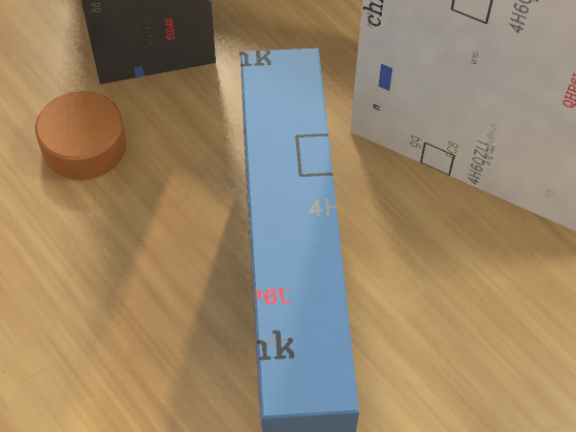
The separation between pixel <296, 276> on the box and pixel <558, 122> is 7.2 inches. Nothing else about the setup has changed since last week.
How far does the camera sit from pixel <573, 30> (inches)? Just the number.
20.5

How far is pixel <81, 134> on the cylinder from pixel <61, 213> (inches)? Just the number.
2

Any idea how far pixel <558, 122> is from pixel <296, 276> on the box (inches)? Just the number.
7.2

